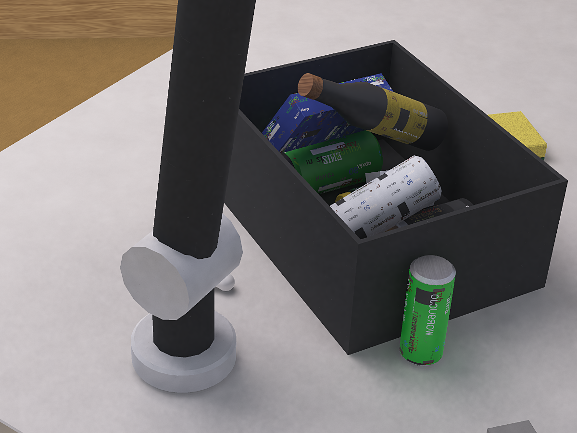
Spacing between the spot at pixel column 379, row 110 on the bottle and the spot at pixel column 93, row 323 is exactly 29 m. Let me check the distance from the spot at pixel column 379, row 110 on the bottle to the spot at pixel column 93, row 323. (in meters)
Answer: About 0.46 m, going by the photo. Is 29 m a typo?
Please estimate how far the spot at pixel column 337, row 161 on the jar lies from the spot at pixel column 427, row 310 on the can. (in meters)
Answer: 0.36 m
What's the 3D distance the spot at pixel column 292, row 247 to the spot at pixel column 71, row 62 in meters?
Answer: 2.53 m
